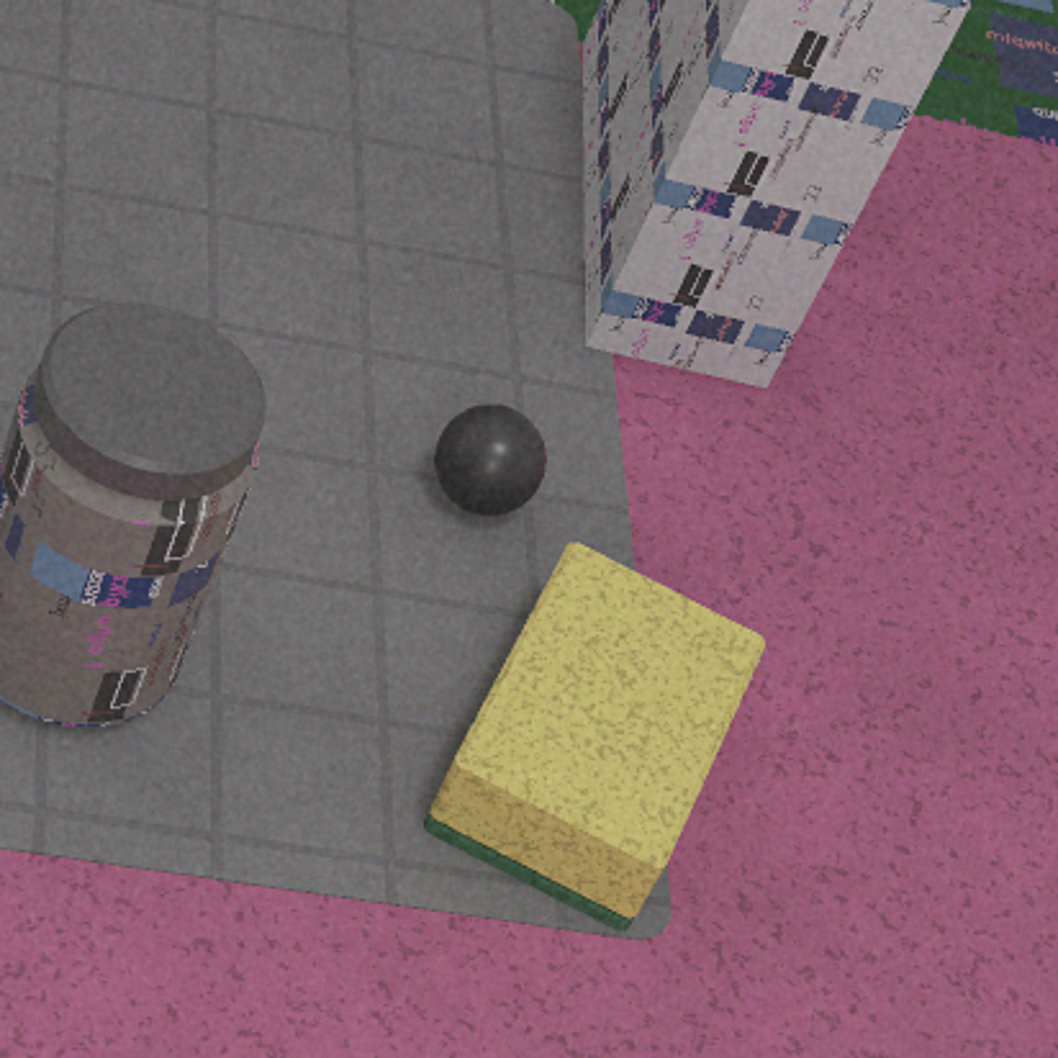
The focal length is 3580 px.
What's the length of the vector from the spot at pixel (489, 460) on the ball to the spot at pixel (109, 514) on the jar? Approximately 0.185 m
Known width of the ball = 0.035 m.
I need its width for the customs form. 0.035 m
